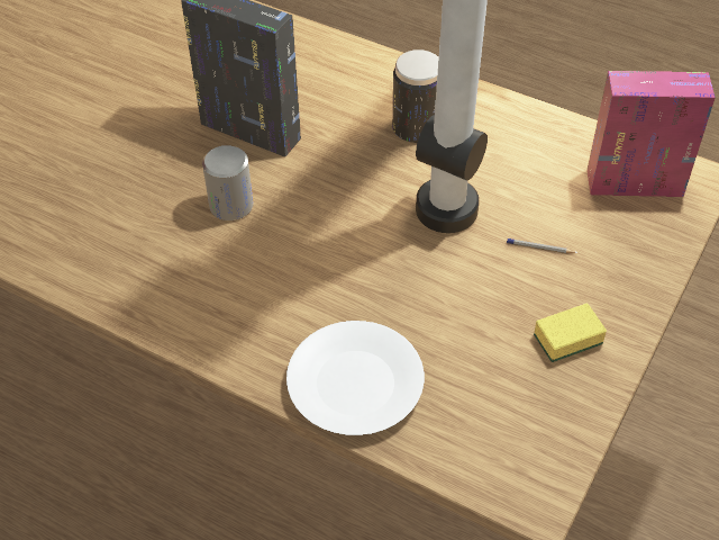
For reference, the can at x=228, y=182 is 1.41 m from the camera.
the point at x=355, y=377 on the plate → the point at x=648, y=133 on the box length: 0.5 m
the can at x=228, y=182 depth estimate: 1.41 m
